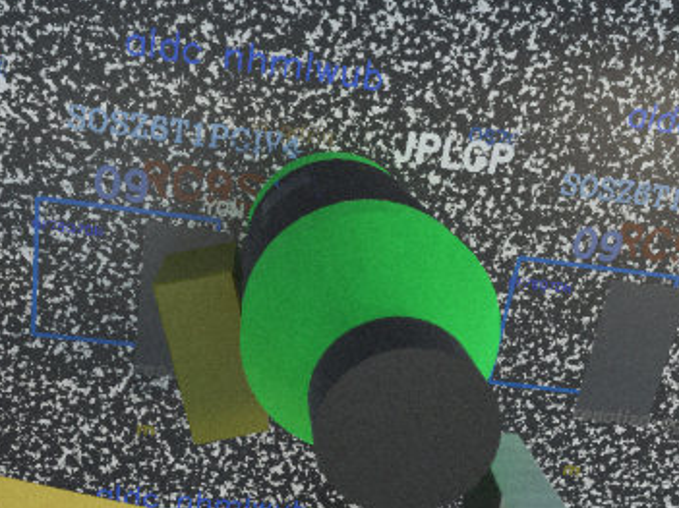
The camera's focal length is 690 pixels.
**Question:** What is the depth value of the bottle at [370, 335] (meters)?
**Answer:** 0.111

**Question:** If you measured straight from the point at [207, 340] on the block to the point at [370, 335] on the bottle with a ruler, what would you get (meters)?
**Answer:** 0.097

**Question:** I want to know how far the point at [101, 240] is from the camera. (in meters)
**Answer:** 0.217

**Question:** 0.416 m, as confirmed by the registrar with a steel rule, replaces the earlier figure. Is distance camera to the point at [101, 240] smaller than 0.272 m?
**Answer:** no

